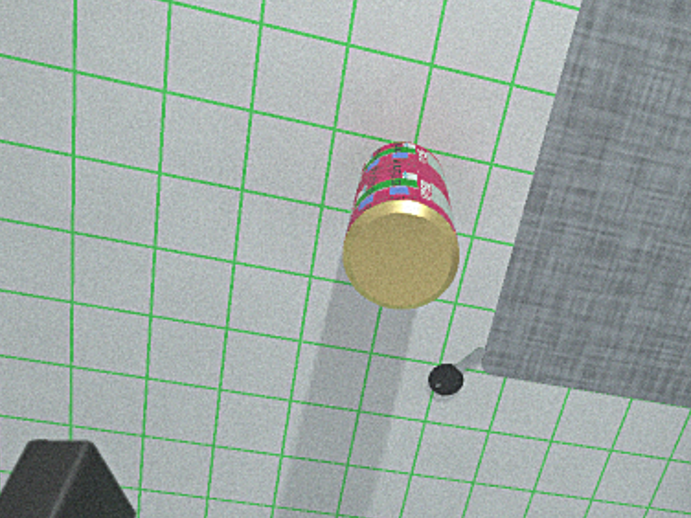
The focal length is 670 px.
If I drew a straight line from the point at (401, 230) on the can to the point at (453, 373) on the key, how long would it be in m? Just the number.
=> 0.203
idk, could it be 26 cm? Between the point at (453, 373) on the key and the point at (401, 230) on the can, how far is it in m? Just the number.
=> 0.203
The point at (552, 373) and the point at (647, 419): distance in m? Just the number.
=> 0.088
